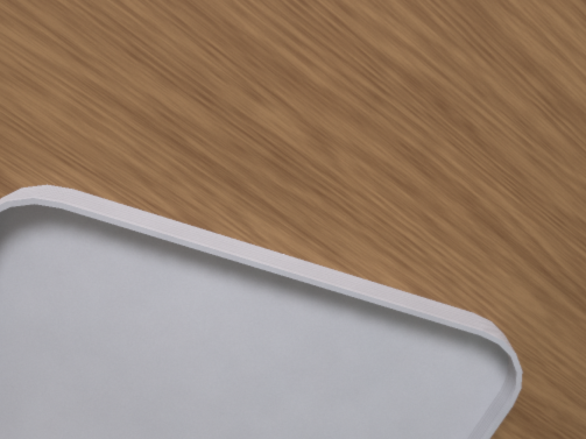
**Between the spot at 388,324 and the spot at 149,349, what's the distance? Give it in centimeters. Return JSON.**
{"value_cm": 8.9}

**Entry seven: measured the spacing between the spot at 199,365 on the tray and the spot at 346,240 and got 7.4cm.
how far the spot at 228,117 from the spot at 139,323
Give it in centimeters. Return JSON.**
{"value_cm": 8.3}

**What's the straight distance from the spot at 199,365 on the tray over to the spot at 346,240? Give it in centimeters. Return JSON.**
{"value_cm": 7.4}

